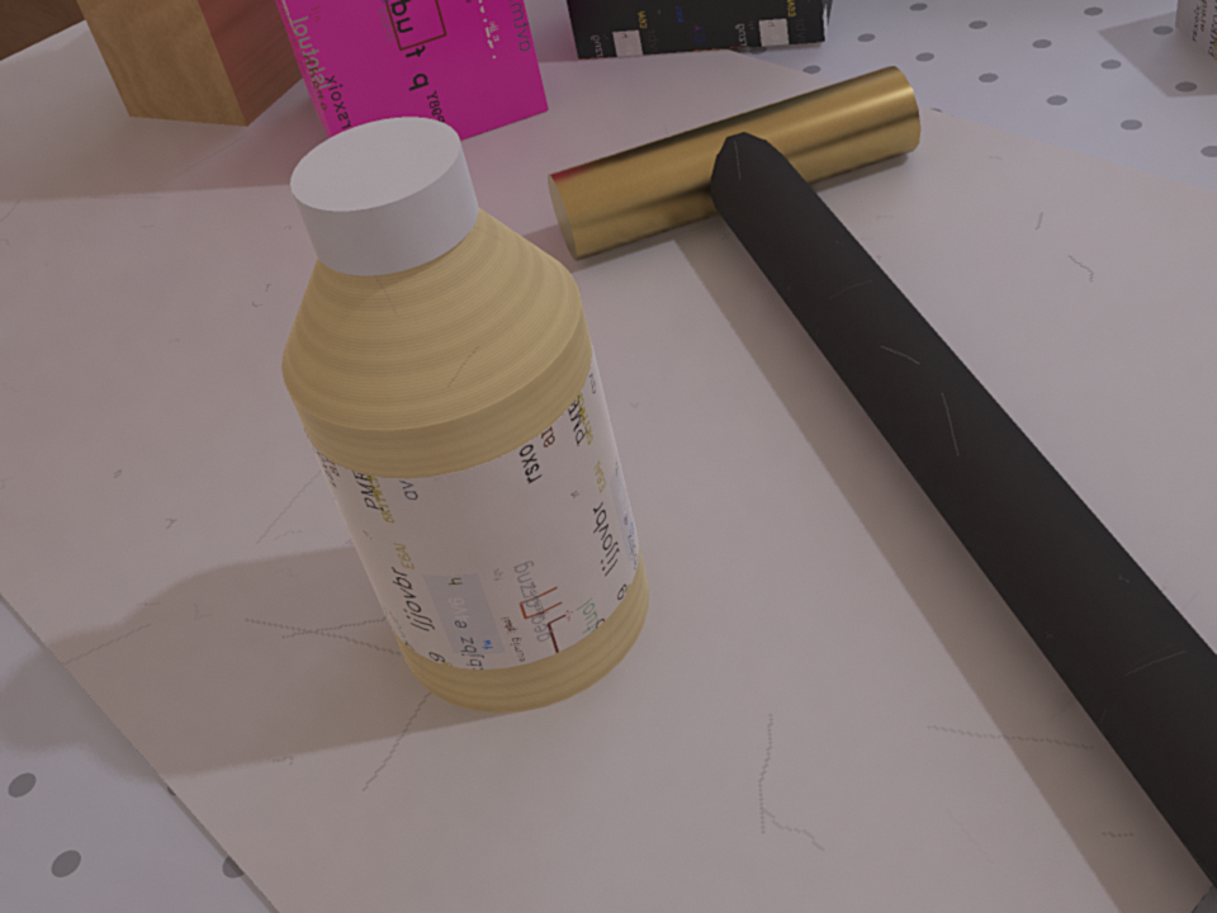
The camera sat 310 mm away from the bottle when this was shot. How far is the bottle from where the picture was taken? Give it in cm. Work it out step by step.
Distance ≈ 31.0 cm (from the question)
Answer: 31.0 cm
